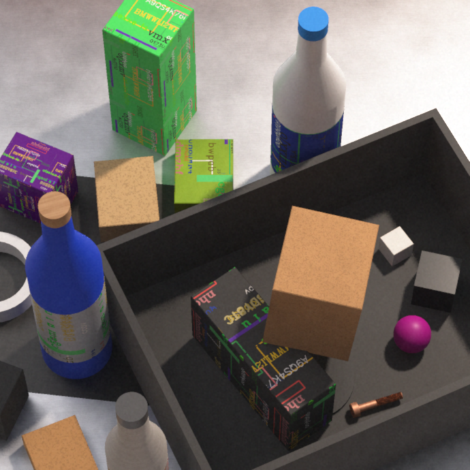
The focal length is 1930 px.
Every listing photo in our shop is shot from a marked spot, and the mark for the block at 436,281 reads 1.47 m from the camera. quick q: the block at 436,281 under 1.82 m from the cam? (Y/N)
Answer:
Y
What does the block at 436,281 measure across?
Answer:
0.03 m
